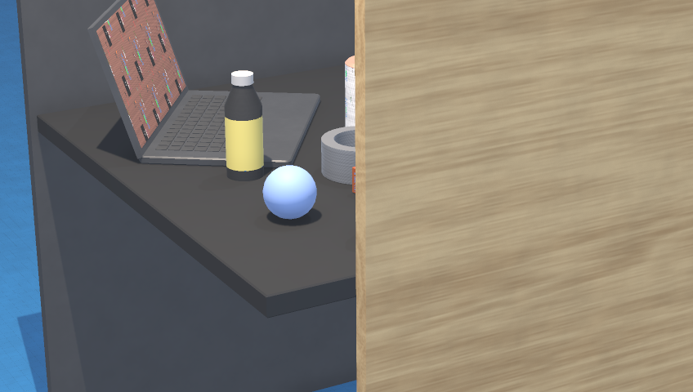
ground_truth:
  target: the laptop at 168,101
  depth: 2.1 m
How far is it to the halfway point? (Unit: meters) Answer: 1.05
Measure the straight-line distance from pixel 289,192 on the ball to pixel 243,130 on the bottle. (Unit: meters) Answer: 0.15
